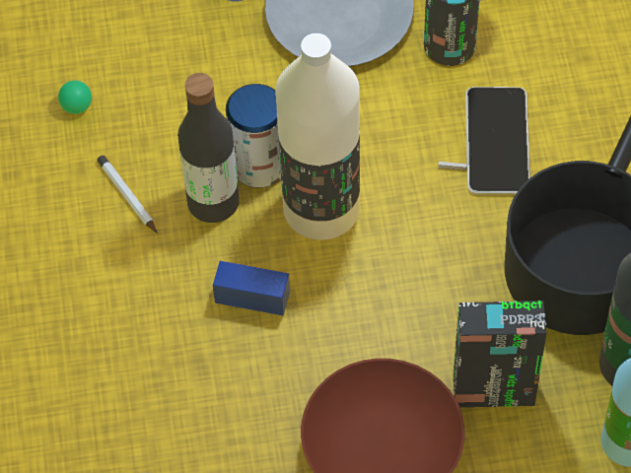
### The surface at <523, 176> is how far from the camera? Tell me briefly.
Roughly 7.6 feet.

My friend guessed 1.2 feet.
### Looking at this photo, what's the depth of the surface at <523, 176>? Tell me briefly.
I'd say 7.6 feet.

